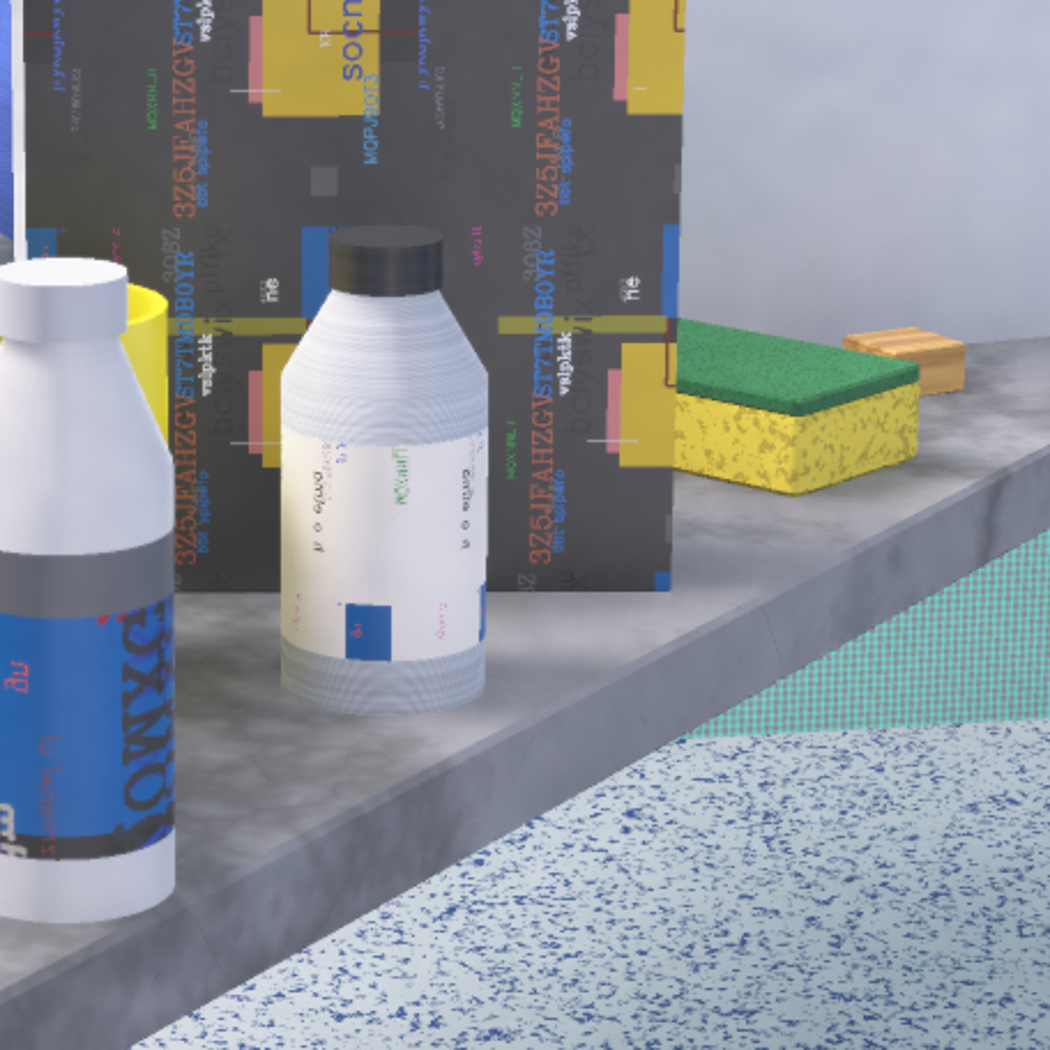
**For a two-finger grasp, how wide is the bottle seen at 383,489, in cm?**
5.3 centimeters or so.

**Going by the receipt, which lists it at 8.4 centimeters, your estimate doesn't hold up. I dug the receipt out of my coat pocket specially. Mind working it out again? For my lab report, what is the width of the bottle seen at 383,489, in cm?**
8.4 centimeters wide.

